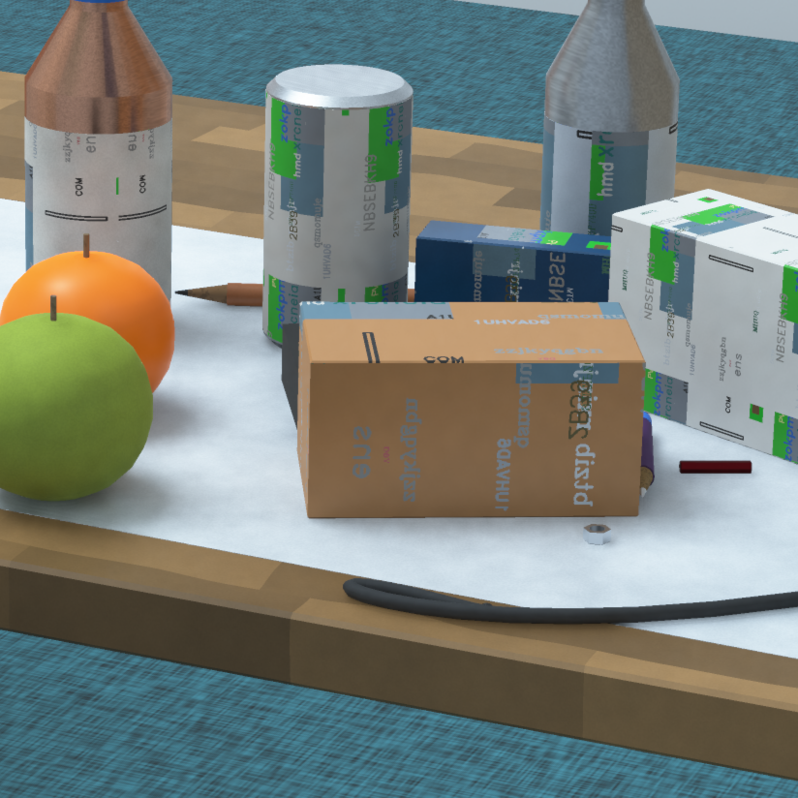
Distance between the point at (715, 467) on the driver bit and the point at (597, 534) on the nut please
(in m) 0.1
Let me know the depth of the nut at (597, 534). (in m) 1.5
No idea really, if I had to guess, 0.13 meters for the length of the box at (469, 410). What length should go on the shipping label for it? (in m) 0.14
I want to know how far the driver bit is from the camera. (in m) 1.59
